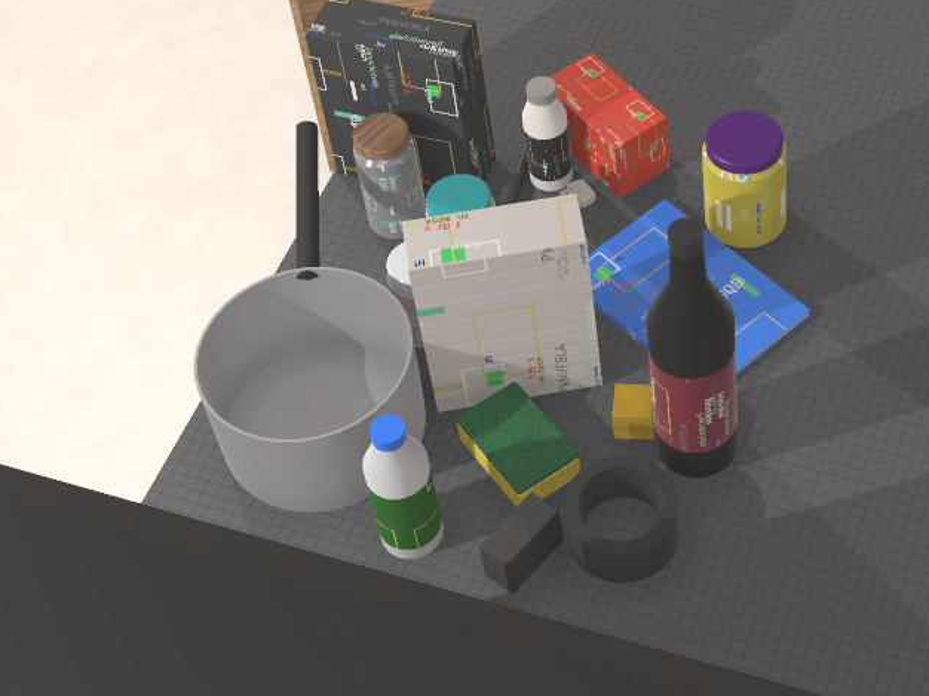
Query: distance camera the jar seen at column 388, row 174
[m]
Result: 2 m
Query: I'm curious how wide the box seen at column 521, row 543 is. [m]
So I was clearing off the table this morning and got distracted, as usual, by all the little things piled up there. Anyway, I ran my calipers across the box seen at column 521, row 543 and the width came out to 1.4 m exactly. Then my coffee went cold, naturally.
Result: I think there's been a mix-up: it looks like 0.05 m, not 1.4 m.
